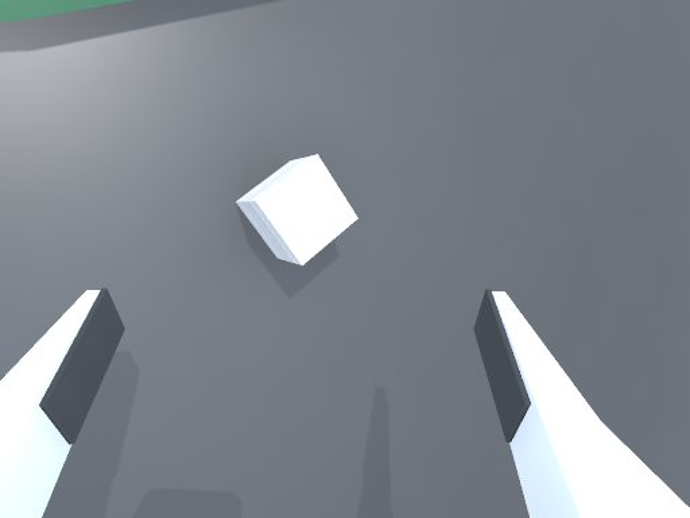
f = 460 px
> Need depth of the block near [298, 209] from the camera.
Around 17 cm
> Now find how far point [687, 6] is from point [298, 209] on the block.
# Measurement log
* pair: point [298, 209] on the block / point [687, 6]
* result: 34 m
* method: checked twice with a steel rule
It looks closer to 34 cm, so I'd double-check that 34 m.
